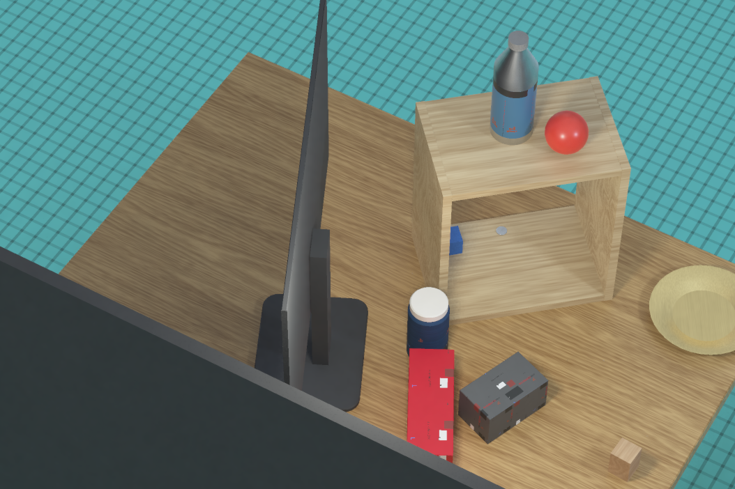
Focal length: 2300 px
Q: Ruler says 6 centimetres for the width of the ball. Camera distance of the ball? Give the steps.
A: Physical size = 6.0 cm (your figure)
Opposite edges: (544, 132), (588, 132)
Apparent size = 588 - 544 = 44 px
Depth = focal length * physical size / apparent size = 2300 * 6.0 / 44 = 313.6 cm
